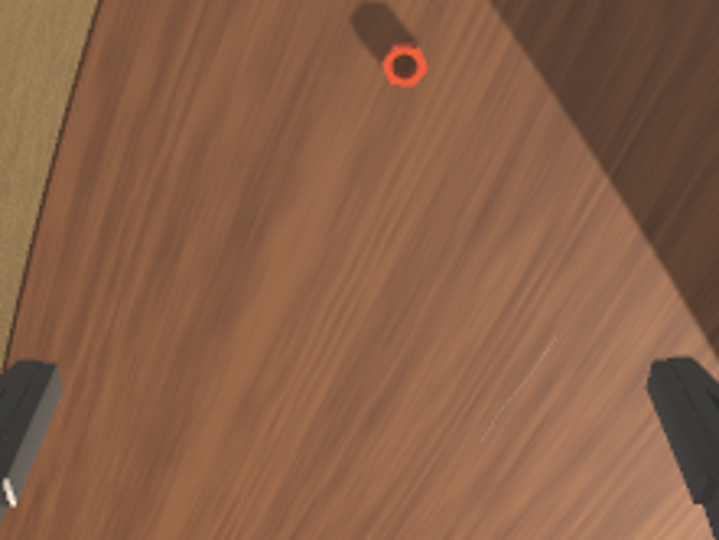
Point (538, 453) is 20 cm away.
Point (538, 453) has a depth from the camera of 20 cm.
